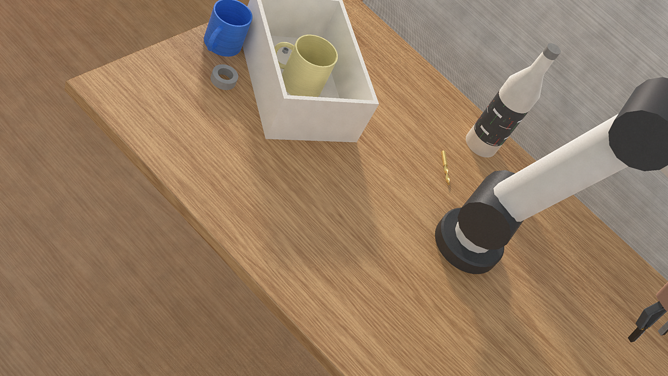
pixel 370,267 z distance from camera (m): 1.53
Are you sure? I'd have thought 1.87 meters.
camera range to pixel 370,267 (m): 1.53
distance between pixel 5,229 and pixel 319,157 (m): 0.98
